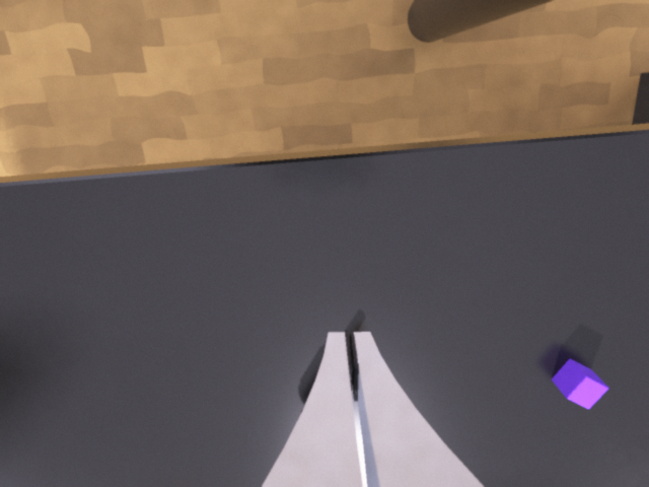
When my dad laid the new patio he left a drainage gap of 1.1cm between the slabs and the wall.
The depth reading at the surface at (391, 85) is 89.3cm.
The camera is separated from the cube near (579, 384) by 30.4cm.
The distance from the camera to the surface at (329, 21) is 84.8cm.
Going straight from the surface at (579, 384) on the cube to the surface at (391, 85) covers 73cm.
